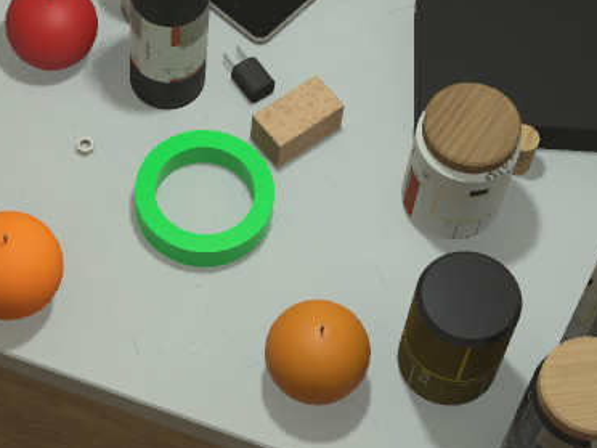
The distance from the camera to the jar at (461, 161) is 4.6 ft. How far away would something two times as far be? 9.2 ft
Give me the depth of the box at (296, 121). 4.9 ft
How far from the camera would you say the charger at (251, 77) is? 5 ft
